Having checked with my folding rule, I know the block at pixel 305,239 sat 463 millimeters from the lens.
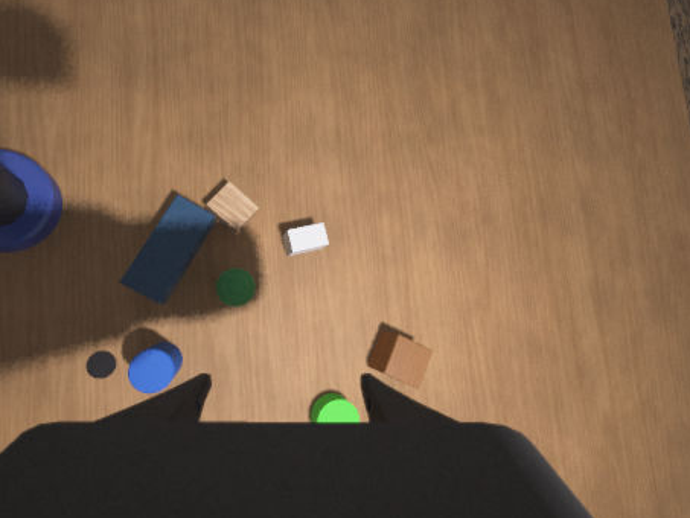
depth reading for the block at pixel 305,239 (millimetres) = 463
